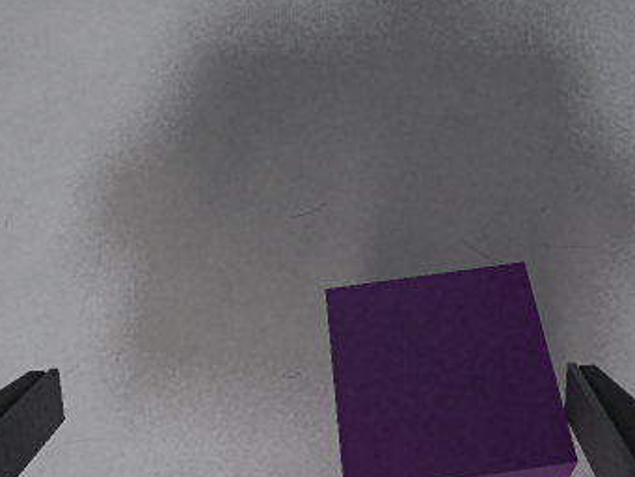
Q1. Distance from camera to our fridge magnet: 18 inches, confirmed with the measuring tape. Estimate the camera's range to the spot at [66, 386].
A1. Around 6 inches.

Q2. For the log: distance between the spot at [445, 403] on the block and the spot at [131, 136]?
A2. Around 4.5 inches.

